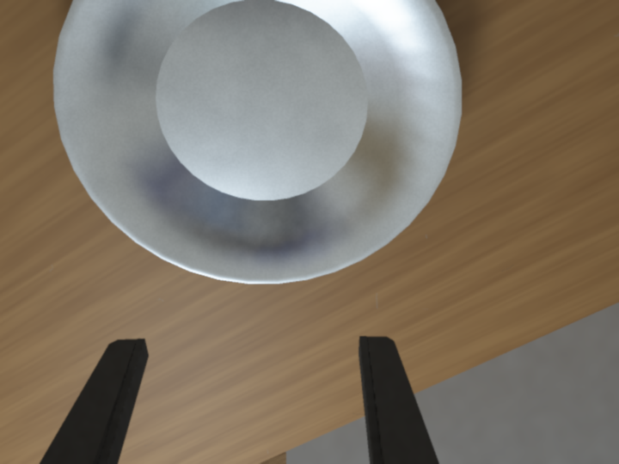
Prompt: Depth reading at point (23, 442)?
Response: ~0.338 m

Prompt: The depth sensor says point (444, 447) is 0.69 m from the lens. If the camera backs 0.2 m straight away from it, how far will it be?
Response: 0.89 m

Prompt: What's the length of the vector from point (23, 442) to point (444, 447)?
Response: ~0.491 m

